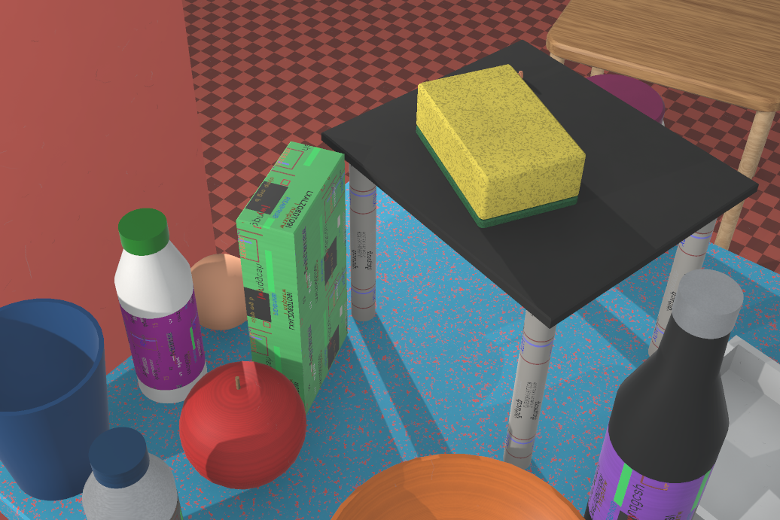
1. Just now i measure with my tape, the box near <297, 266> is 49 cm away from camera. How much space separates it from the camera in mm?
490
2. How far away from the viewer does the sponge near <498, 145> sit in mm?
480
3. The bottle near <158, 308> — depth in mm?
522
